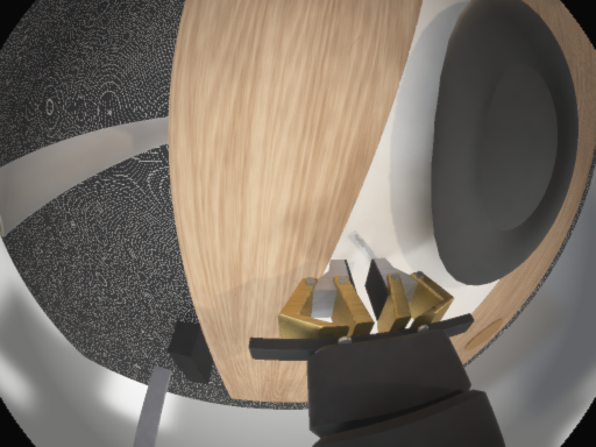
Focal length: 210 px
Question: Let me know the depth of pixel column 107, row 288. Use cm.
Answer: Pixel column 107, row 288 sits 119.5 centimeters from the camera.

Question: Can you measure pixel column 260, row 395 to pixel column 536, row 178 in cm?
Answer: Pixel column 260, row 395 and pixel column 536, row 178 are 45.7 centimeters apart.

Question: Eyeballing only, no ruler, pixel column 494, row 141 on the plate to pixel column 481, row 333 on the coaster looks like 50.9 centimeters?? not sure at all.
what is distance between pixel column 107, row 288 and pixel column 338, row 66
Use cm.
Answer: Between pixel column 107, row 288 and pixel column 338, row 66, the distance is 200.8 centimeters.

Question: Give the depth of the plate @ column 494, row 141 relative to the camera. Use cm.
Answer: The plate @ column 494, row 141 sits 8.9 centimeters from the camera.

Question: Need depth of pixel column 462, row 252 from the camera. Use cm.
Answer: In camera coordinates, pixel column 462, row 252 has a depth of 11.9 centimeters.

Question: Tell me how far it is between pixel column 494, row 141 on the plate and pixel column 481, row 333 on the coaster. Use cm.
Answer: As the crow flies, pixel column 494, row 141 on the plate to pixel column 481, row 333 on the coaster is 33.9 centimeters.

